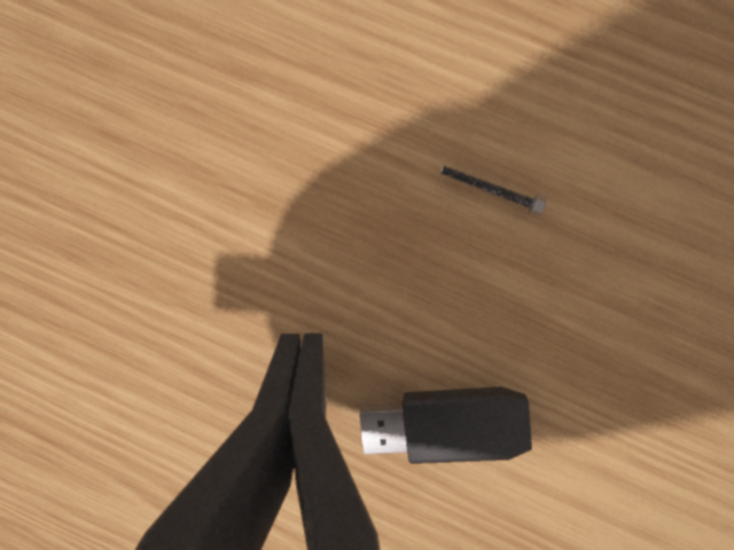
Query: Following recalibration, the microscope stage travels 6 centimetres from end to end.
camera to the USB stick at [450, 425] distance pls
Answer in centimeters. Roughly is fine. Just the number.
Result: 14
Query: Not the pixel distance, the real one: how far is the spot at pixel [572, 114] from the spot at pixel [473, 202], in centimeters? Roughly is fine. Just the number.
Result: 3
